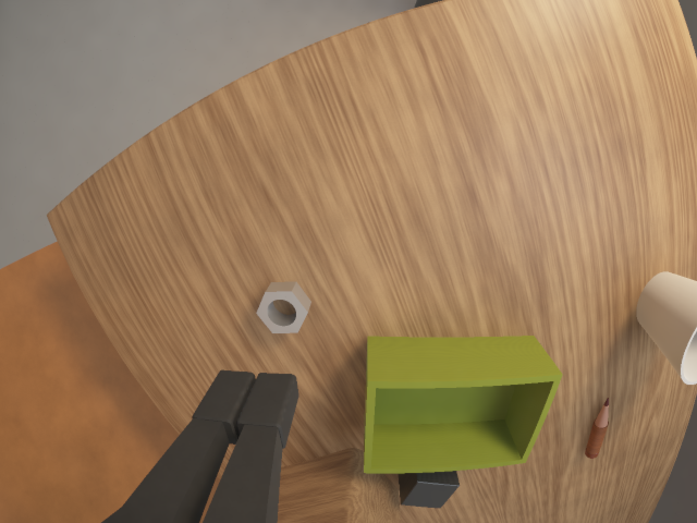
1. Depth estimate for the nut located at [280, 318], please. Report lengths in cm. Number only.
25.2
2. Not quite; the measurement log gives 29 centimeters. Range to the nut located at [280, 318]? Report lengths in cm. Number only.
29
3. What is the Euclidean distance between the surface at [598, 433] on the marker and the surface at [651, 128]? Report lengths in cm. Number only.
34.6
